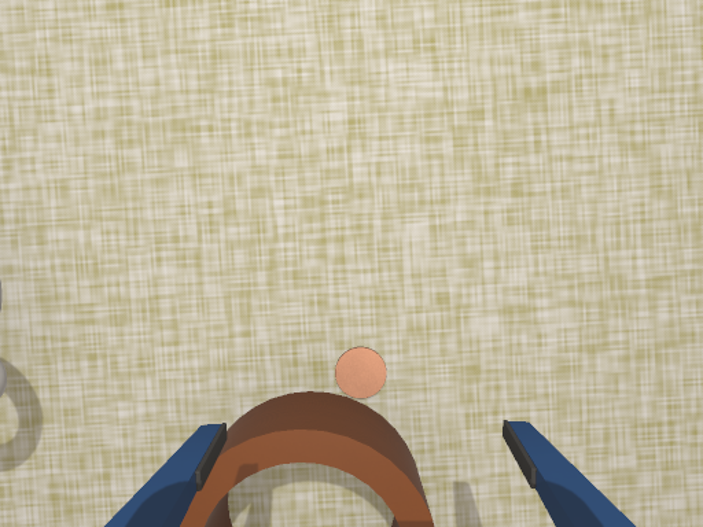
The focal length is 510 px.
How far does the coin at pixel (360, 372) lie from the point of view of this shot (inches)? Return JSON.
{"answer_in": 9}
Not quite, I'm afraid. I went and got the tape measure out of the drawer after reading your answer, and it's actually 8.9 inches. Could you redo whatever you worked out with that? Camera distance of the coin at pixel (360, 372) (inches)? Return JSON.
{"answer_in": 8.9}
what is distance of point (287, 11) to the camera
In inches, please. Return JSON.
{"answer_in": 8.8}
